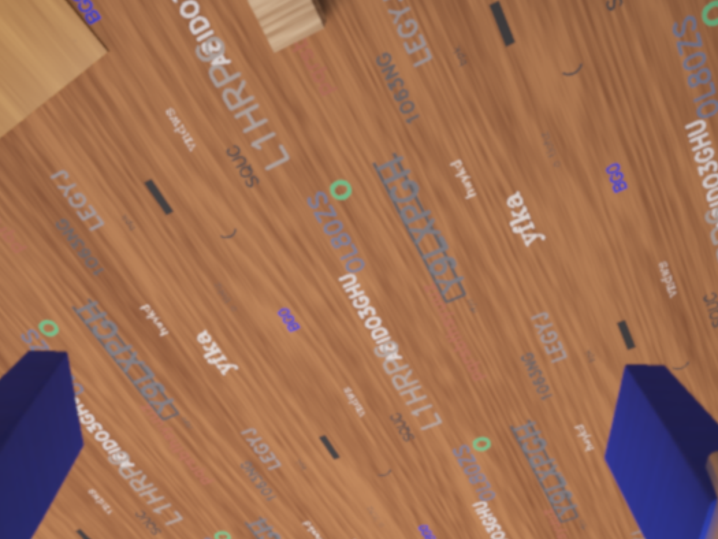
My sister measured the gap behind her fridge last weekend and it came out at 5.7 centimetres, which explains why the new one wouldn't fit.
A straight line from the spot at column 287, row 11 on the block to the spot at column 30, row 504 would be 19.8 centimetres long.
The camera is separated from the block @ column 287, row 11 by 24.9 centimetres.
